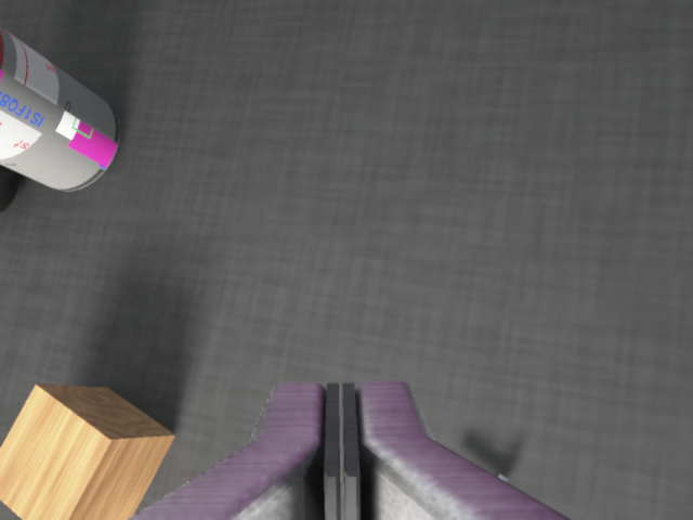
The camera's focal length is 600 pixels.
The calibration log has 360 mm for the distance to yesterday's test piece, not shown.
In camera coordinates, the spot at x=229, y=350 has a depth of 329 mm.
